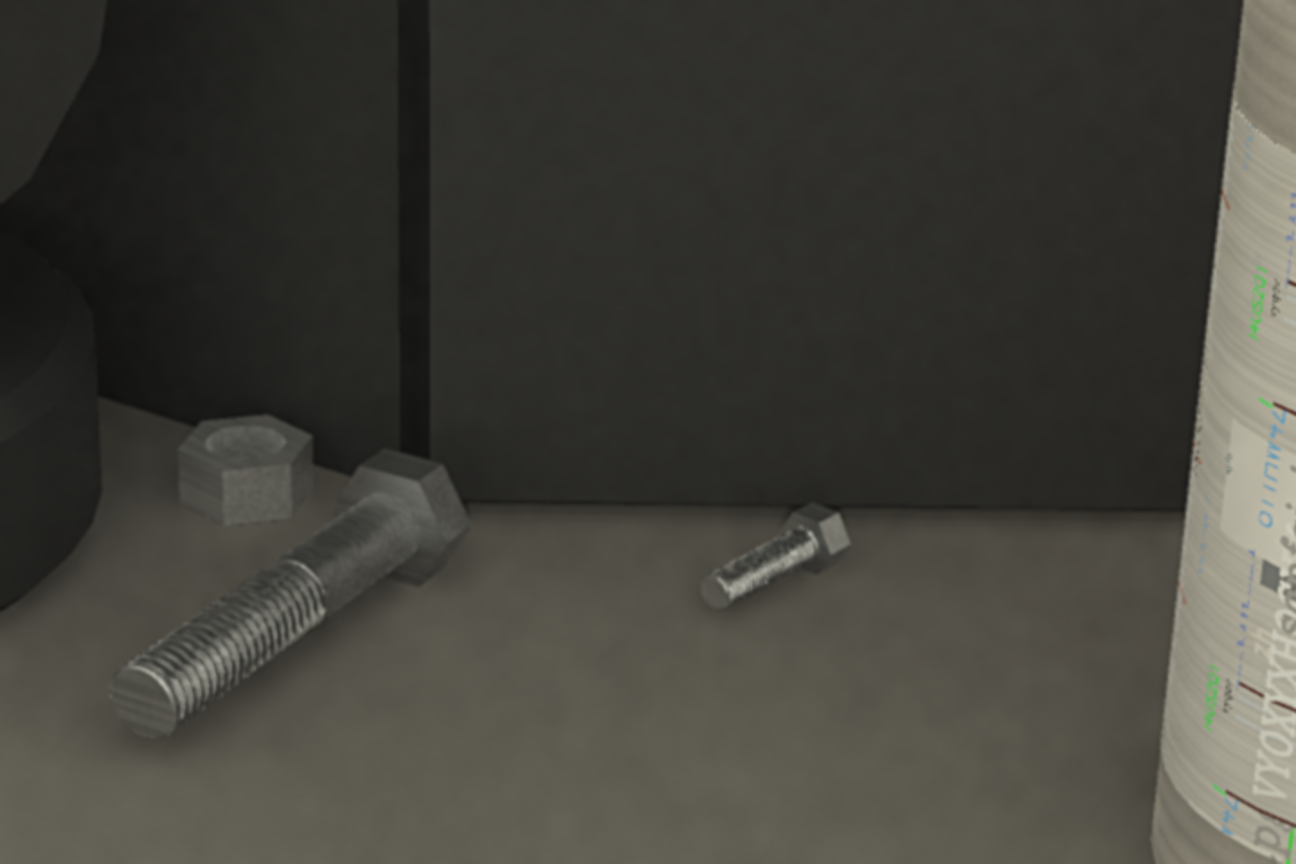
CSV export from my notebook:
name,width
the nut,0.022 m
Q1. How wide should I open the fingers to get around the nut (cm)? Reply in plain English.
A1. It's 2.2 cm.

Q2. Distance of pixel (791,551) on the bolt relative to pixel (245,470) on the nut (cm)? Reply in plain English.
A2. 9.1 cm

